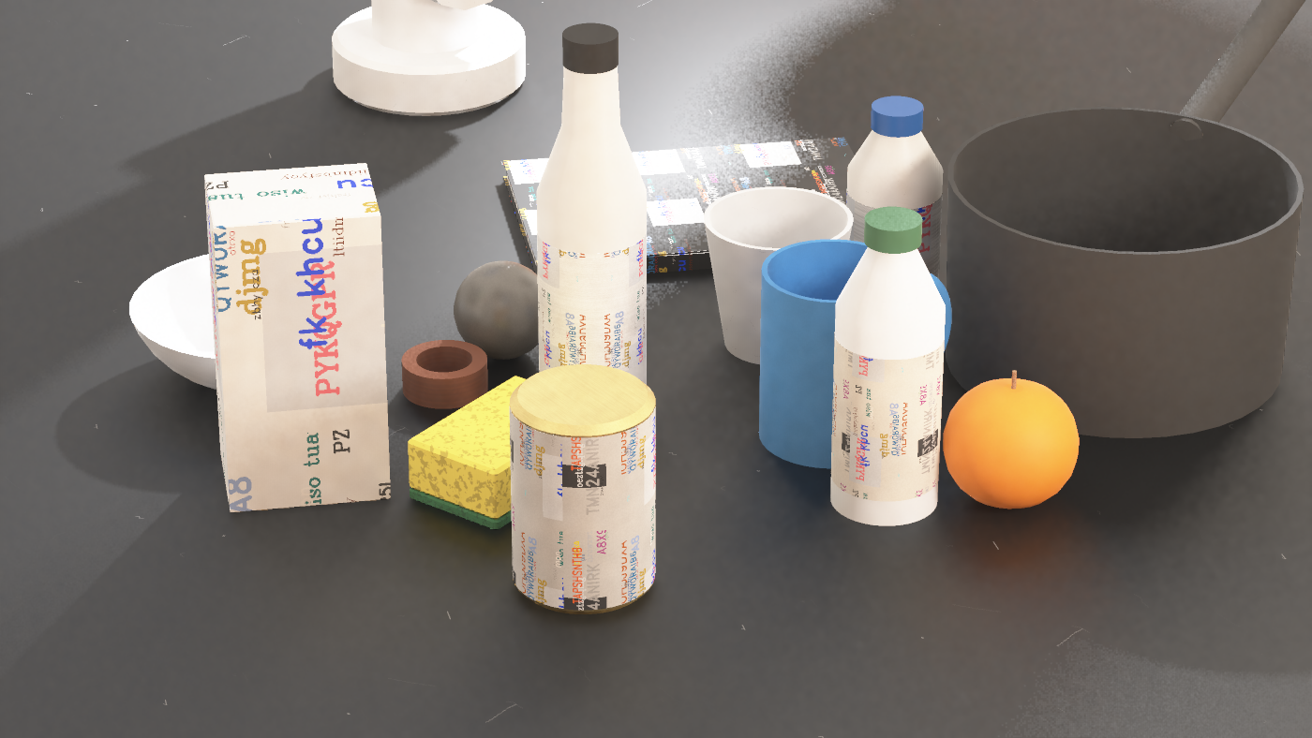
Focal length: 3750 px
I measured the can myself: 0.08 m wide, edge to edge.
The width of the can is 0.08 m.
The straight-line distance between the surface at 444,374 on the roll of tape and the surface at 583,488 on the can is 0.28 m.
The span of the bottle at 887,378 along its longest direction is 0.19 m.
